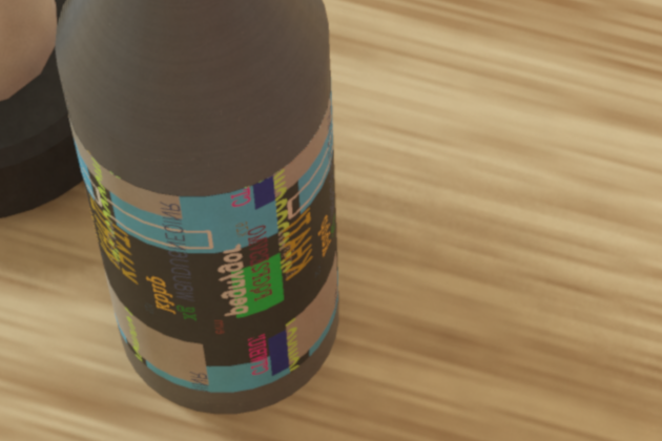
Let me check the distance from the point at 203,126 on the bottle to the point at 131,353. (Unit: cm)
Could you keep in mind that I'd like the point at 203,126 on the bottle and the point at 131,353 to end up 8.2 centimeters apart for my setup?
14.1 centimeters.
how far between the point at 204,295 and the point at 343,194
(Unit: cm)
10.9 centimeters.
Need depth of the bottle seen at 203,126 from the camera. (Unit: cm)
48.1 centimeters.
